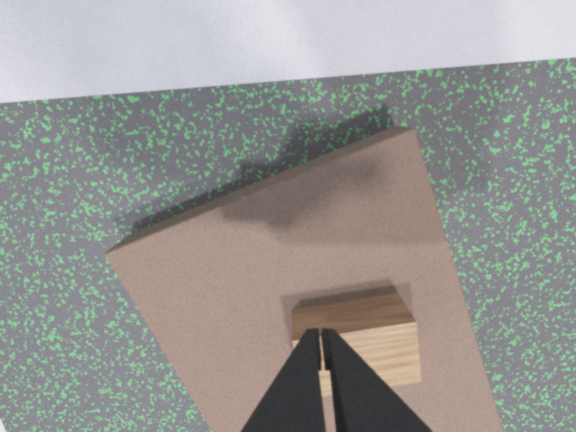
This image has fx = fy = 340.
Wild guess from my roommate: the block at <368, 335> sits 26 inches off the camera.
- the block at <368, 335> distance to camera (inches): 6.5
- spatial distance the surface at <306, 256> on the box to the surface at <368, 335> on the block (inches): 2
